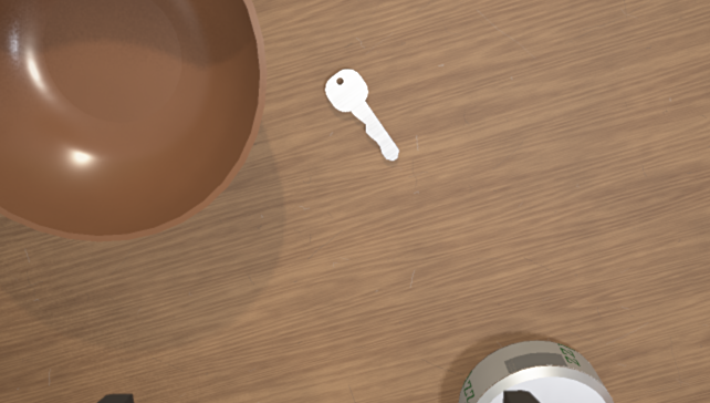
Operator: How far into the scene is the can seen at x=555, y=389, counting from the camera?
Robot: The can seen at x=555, y=389 sits about 36 cm away.
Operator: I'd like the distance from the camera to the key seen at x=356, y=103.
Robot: 34 cm.
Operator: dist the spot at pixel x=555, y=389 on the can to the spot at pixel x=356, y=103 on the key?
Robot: Estimated: 18.5 cm.
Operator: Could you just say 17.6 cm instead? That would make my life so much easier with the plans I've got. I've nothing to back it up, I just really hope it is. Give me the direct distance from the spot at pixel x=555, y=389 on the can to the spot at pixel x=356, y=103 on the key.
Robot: Roughly 18.5 cm in a straight line.
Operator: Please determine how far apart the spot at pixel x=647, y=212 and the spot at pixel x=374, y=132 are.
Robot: That's roughly 15.5 cm.
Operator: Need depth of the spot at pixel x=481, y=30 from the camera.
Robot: 33.3 cm or so.
